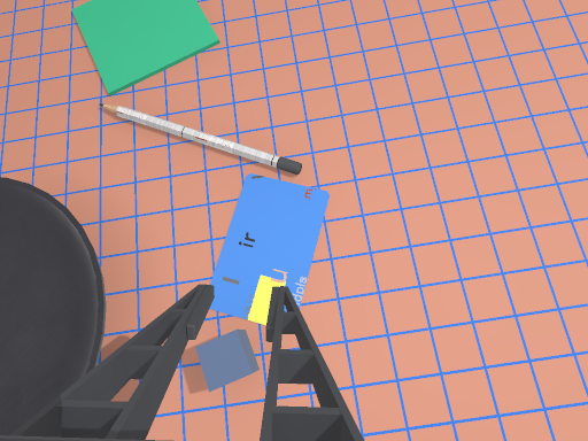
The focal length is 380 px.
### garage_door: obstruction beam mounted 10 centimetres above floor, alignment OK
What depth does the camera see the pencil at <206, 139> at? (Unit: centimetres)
24.2 centimetres

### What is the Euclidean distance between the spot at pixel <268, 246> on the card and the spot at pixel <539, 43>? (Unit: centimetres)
22.4 centimetres

